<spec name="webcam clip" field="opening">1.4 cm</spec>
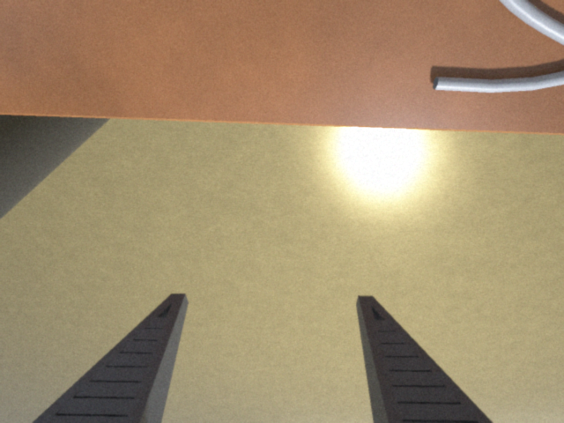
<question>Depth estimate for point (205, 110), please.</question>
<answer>approximately 18 cm</answer>
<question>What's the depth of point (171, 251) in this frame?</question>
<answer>approximately 124.4 cm</answer>
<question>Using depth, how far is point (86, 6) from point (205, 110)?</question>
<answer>approximately 6.9 cm</answer>
